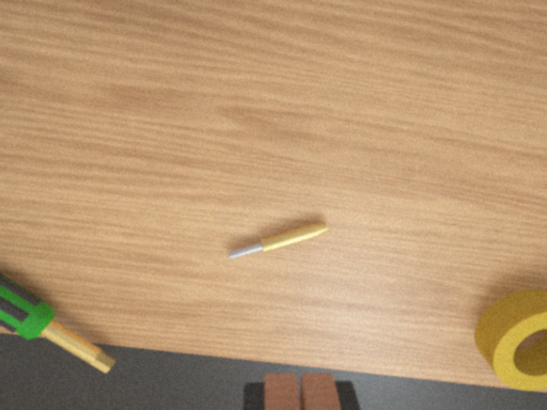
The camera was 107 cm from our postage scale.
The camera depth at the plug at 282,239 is 18 cm.
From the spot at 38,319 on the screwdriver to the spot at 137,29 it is 15 cm.
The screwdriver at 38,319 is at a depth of 19 cm.
